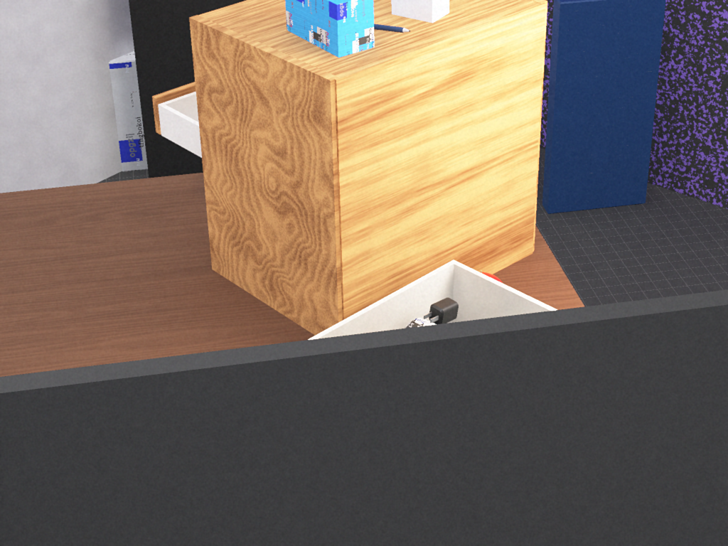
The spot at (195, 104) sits 223 centimetres from the camera.
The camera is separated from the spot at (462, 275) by 196 centimetres.
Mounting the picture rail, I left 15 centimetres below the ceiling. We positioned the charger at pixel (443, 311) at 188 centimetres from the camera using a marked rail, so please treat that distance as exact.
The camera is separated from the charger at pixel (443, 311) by 188 centimetres.
